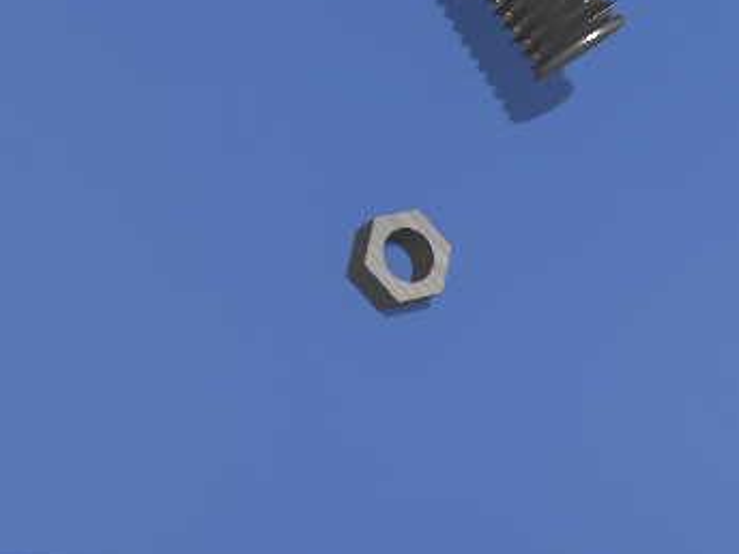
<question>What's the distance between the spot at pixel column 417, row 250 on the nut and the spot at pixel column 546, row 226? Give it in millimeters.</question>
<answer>The segment joining the spot at pixel column 417, row 250 on the nut and the spot at pixel column 546, row 226 has a length of 27 millimetres.</answer>
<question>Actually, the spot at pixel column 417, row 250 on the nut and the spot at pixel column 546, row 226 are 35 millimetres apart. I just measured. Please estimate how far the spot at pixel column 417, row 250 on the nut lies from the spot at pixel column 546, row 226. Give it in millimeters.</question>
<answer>The Euclidean distance from the spot at pixel column 417, row 250 on the nut to the spot at pixel column 546, row 226 measures 35 millimetres.</answer>
